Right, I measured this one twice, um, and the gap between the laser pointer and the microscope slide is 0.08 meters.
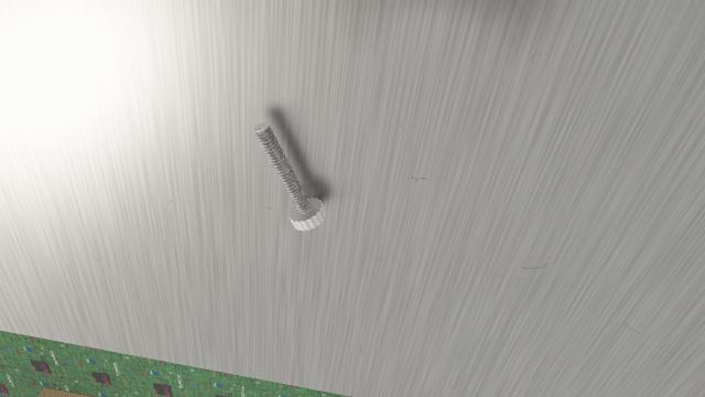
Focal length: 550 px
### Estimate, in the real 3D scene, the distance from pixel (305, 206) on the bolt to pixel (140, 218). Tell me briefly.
Around 0.08 meters.

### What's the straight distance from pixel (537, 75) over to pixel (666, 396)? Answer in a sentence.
I get 0.2 meters.

